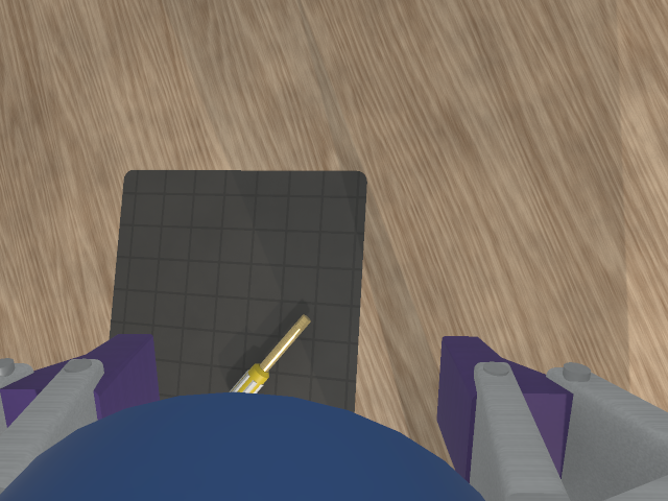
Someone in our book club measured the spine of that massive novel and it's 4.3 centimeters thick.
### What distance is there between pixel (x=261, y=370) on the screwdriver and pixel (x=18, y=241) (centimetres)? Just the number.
28.5

